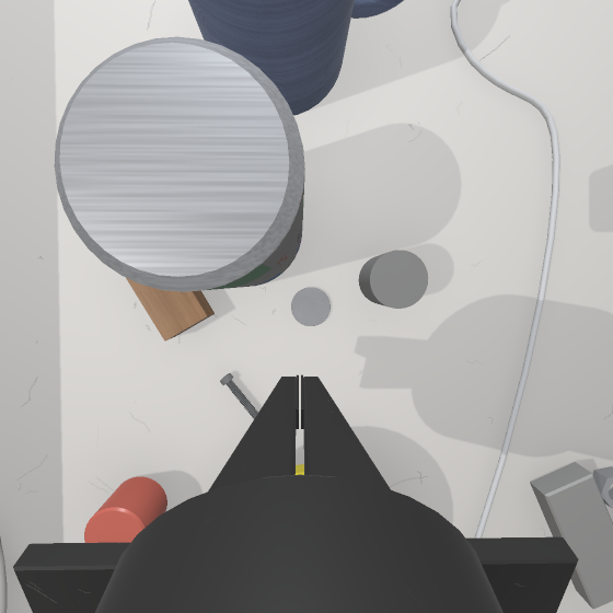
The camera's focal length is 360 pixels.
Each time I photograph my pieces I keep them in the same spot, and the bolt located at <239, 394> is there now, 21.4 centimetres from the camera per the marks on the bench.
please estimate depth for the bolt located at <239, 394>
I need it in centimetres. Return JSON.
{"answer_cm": 21.4}
